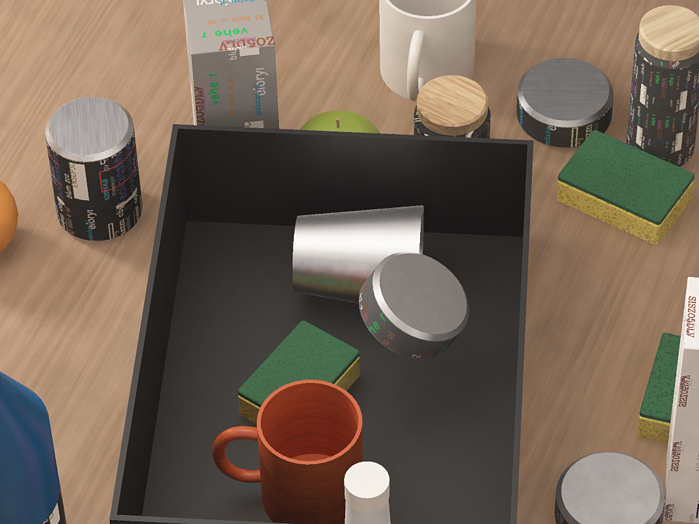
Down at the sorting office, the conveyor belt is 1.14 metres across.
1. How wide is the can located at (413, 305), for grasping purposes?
0.08 metres
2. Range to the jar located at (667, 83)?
2.34 metres
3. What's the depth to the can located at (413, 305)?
2.19 metres
